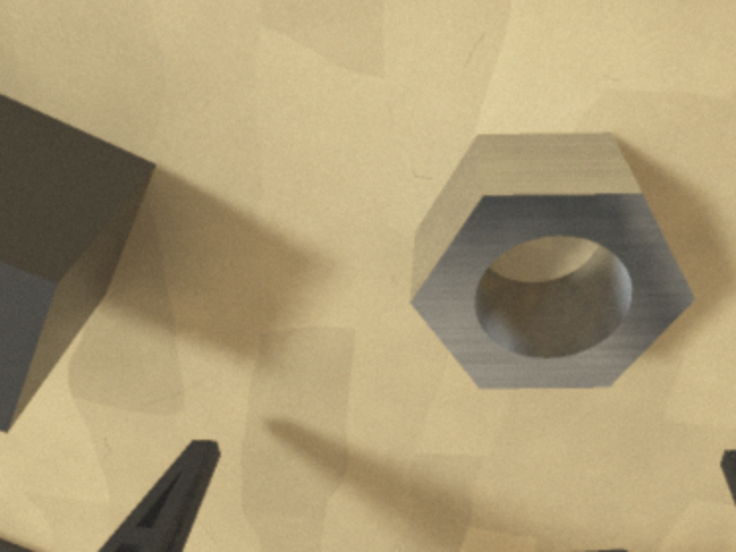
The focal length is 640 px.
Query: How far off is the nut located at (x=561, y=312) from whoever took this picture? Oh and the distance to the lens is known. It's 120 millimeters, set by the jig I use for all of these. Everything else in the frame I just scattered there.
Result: 120 millimeters.
